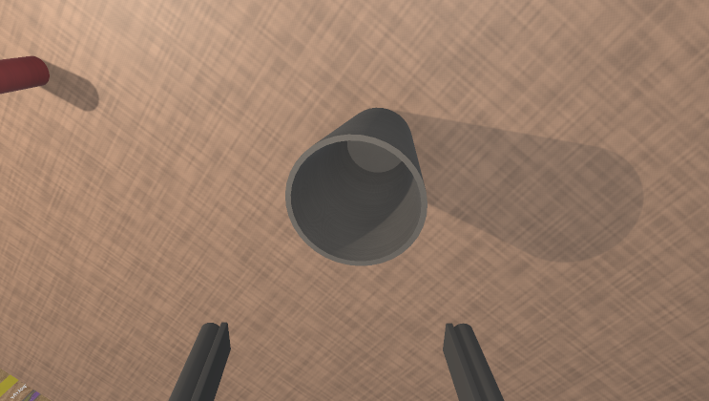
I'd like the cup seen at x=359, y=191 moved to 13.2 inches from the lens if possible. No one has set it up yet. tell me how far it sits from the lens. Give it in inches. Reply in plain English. The depth is 11.6 inches.
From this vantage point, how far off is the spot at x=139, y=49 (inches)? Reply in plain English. Maybe 12.5 inches.
